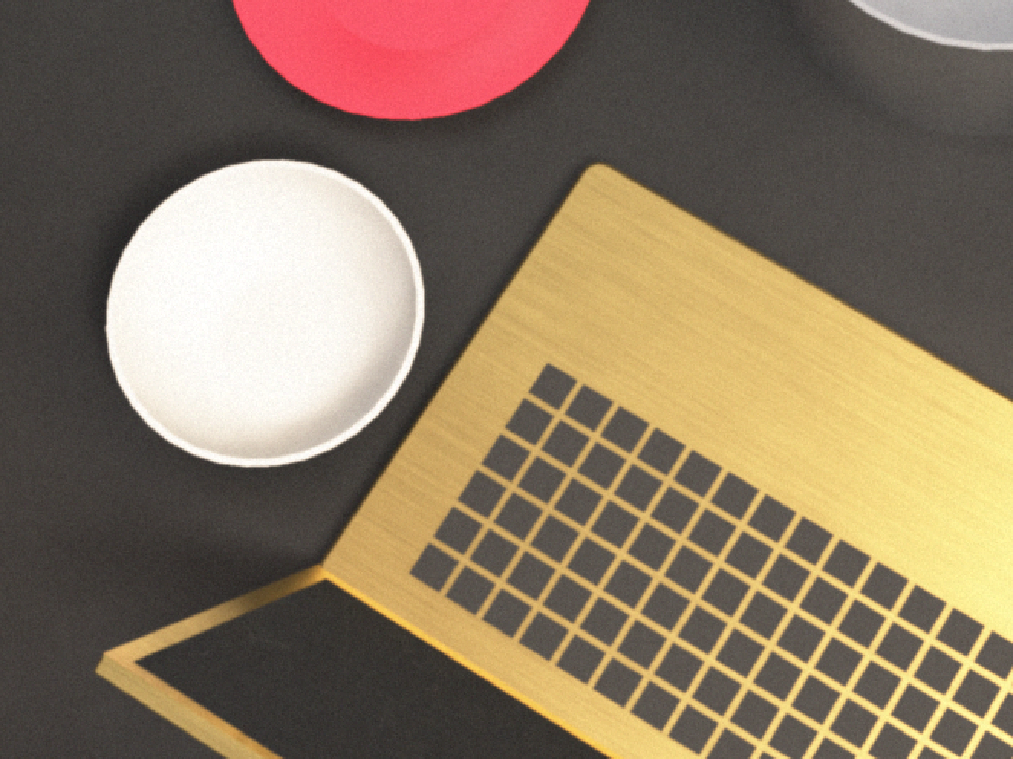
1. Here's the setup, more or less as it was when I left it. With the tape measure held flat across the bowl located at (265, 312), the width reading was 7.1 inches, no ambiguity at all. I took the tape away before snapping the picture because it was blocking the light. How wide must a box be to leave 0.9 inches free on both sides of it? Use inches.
8.9 inches
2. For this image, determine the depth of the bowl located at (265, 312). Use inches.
62.8 inches
